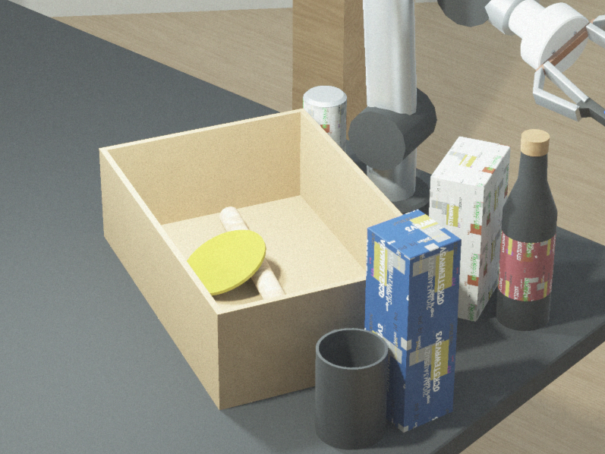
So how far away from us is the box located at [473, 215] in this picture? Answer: 2.1 m
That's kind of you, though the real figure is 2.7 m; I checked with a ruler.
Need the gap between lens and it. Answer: 2.7 m
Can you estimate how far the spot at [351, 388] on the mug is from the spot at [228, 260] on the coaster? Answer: 0.44 m
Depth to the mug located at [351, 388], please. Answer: 2.48 m
